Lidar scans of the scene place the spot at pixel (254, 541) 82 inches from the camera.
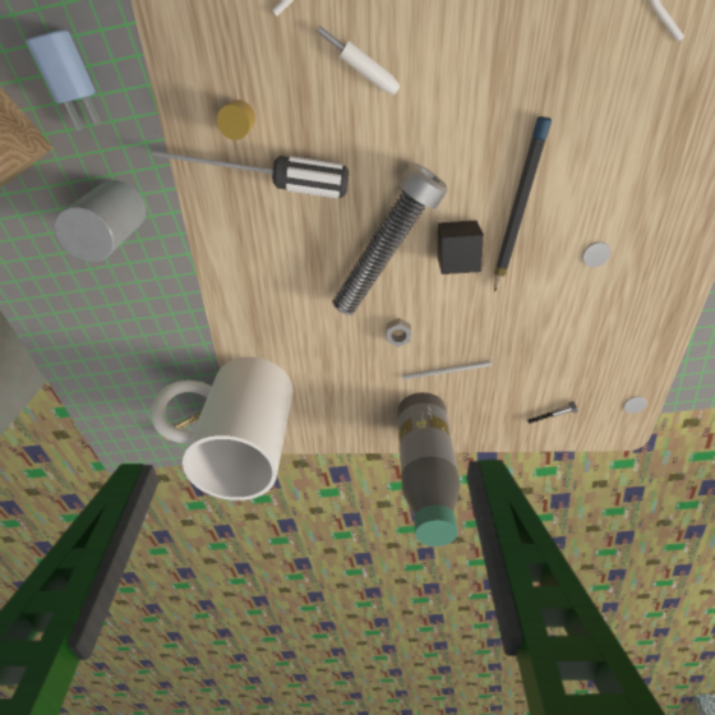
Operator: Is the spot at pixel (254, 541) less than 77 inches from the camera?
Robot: No.
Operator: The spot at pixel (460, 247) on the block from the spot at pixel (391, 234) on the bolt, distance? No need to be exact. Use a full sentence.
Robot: The vector from the spot at pixel (460, 247) on the block to the spot at pixel (391, 234) on the bolt has a length of 2 inches.
